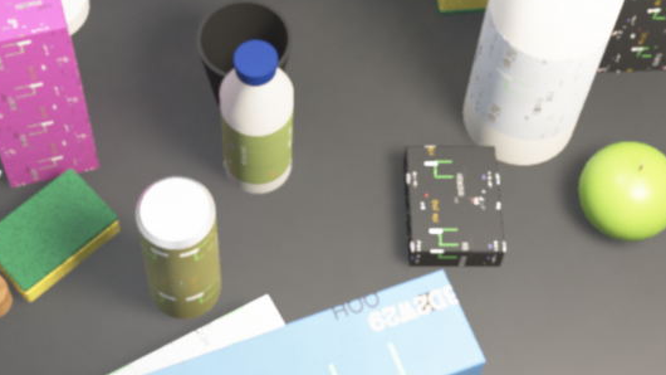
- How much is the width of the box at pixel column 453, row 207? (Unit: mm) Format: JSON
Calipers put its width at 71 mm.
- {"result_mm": 71}
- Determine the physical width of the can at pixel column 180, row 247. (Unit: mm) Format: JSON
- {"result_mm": 50}
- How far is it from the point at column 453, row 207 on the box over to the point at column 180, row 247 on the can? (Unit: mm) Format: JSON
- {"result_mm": 236}
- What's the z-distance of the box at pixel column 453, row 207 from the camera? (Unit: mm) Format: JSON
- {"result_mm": 1032}
